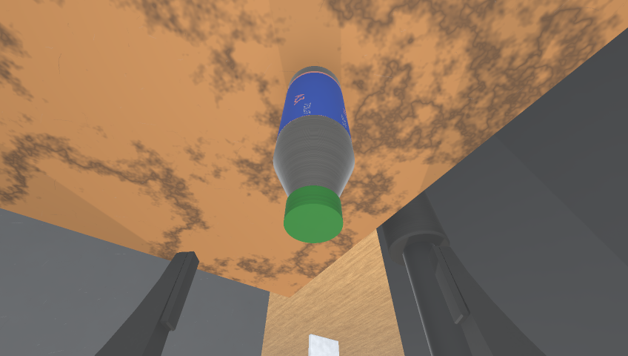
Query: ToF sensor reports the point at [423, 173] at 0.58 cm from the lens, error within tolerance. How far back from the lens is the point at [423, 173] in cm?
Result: About 32.6 cm, going by the photo. Is 0.58 cm a typo?
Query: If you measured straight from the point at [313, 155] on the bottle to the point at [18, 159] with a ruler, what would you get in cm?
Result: 39.2 cm
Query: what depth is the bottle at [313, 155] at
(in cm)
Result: 14.6 cm
